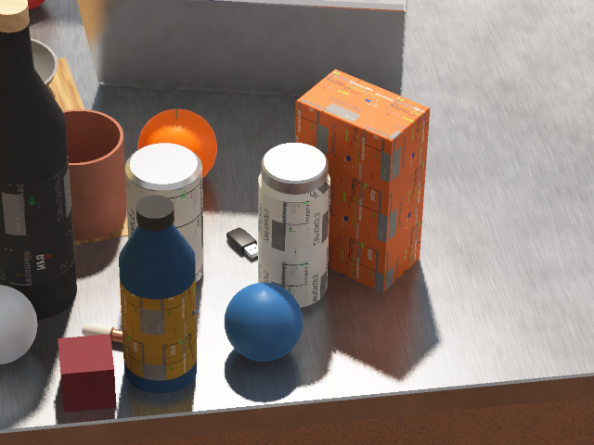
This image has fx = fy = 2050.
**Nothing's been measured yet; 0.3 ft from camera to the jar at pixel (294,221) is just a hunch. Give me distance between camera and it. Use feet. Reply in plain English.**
Depth: 5.7 ft.

